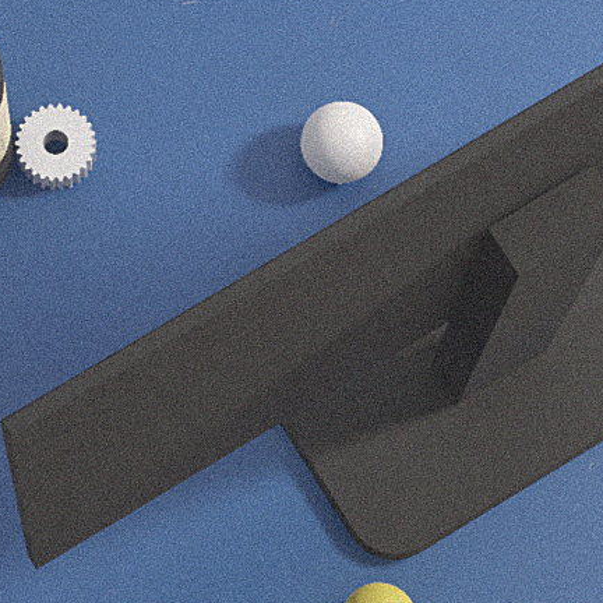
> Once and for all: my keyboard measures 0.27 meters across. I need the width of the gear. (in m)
Around 0.04 meters
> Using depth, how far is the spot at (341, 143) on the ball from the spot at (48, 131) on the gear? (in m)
Around 0.15 meters
